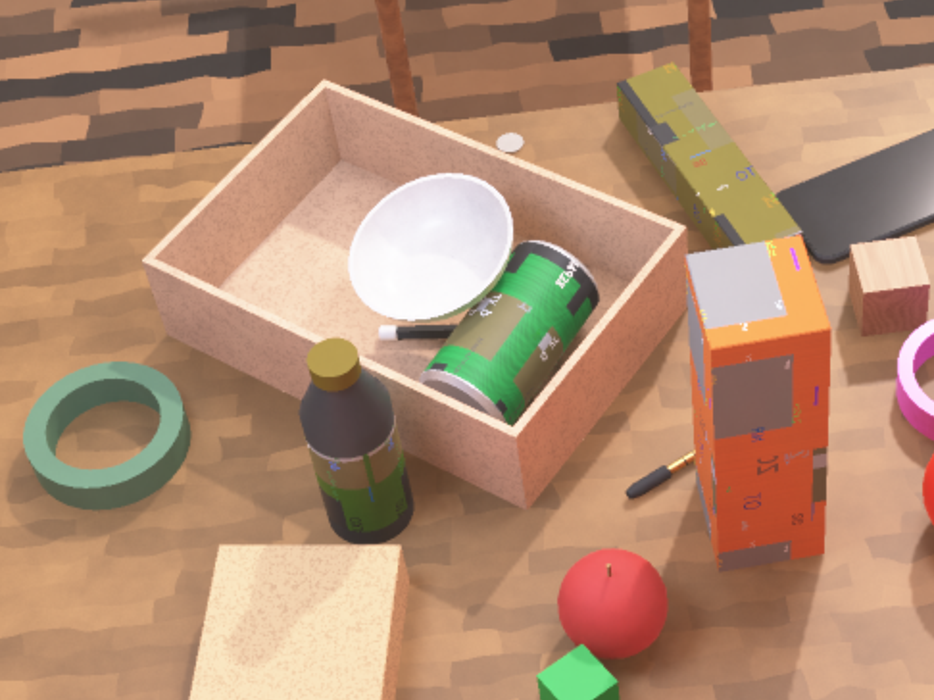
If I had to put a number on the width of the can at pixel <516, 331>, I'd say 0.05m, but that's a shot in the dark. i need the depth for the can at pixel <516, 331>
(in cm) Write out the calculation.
Actual span ≈ 6.3 cm
Opposite edges: (476, 304), (555, 361)
Span in the image = √((555 − 476)² + (361 − 304)²) = 97 px
Focal length ≈ 2070 px
Distance = focal length × actual span / span in the image = 2070 × 6.3 / 97 = 134.4 cm
